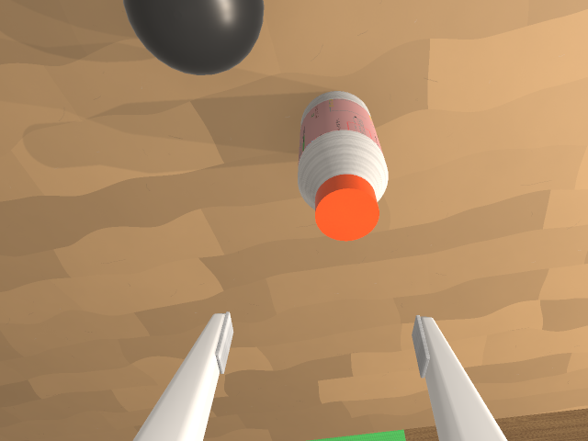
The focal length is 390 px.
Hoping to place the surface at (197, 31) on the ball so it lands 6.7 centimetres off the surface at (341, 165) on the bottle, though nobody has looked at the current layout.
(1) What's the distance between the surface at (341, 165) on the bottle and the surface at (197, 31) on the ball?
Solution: 8.8 centimetres
